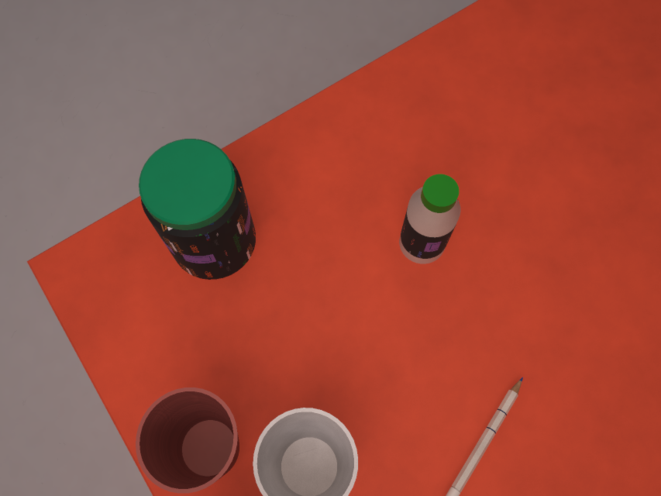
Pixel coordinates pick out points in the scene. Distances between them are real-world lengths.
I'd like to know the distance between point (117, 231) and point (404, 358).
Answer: 31.3 cm
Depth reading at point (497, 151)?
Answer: 68.6 cm
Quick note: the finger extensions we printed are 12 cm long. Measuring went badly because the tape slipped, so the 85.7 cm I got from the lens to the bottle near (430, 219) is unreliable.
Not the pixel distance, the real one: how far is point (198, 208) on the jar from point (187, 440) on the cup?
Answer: 21.5 cm
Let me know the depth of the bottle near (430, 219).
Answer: 55.6 cm
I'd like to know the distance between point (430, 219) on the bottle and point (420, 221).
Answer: 1 cm
